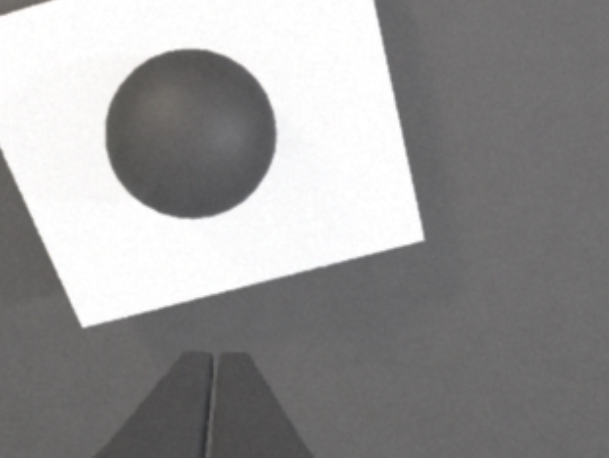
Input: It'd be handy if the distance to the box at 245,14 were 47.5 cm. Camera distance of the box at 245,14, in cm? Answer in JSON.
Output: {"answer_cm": 23.5}
